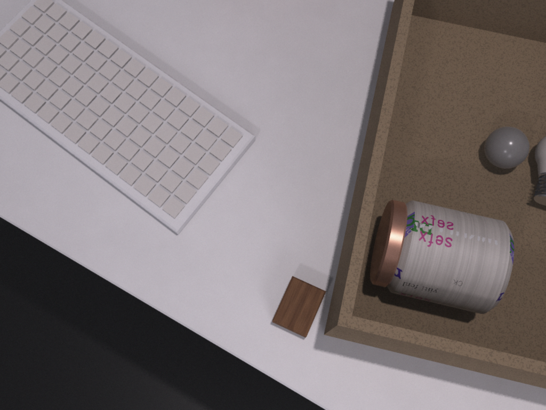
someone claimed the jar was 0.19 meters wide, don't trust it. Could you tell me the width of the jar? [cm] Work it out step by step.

Depth ≈ 52.7 cm
Edges: (432, 302), (453, 210)
Apparent size = √((453 − 432)² + (302 − 210)²) = 94 px
Focal length ≈ 590 px
Actual size = depth × apparent size ÷ focal length = 52.7 × 94 ÷ 590 = 8.4 cm
